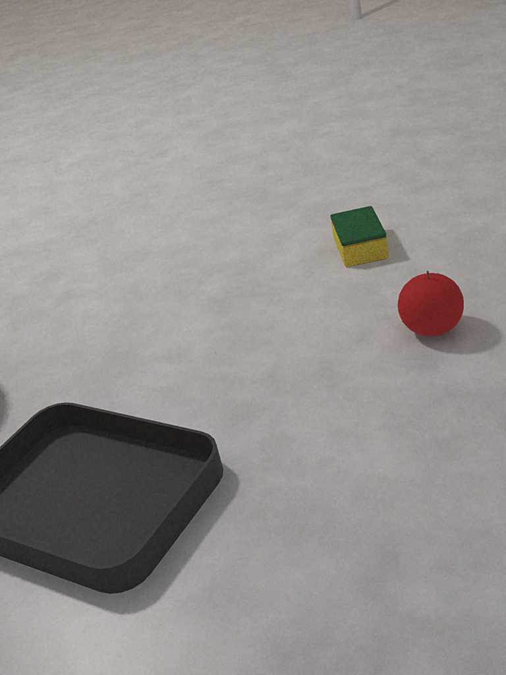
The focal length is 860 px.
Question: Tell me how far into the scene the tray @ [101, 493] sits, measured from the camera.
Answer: The z-distance from the camera to the tray @ [101, 493] is 88 centimeters.

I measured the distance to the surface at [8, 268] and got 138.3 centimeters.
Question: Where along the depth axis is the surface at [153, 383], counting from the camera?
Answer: The distance between the lens and the surface at [153, 383] is 103.3 centimeters.

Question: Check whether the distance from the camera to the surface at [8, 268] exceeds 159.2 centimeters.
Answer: nope

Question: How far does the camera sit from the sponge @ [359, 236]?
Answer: The camera is separated from the sponge @ [359, 236] by 116.3 centimeters.

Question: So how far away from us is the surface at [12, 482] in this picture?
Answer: The scene depth at the surface at [12, 482] is 92.2 centimeters.

